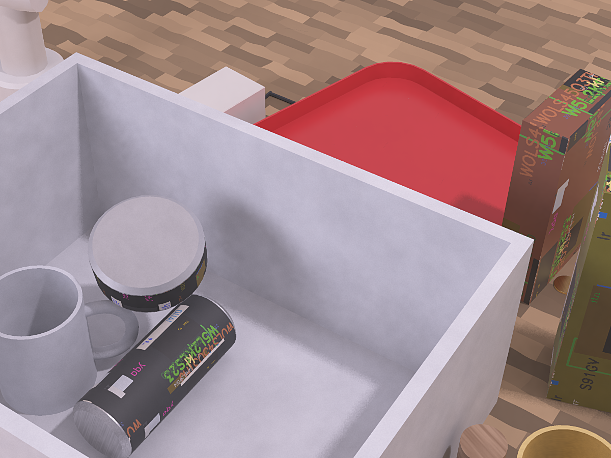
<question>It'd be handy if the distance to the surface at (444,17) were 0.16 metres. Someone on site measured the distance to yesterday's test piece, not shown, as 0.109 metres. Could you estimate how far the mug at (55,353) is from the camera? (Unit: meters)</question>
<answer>0.719 m</answer>
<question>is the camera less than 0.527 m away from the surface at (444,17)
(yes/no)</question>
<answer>No</answer>
